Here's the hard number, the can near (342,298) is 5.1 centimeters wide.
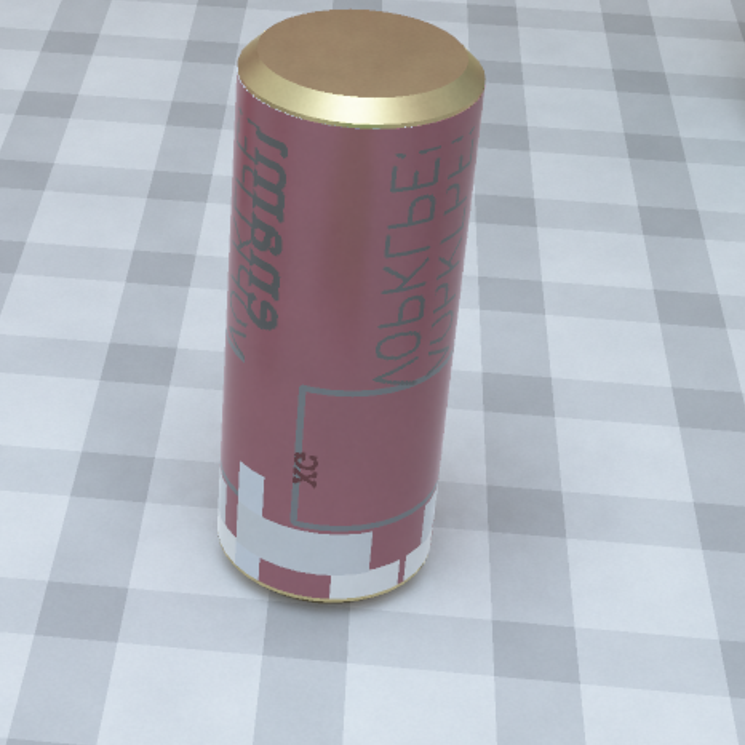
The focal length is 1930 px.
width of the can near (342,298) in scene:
5.1 centimeters
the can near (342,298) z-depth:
41.2 centimeters
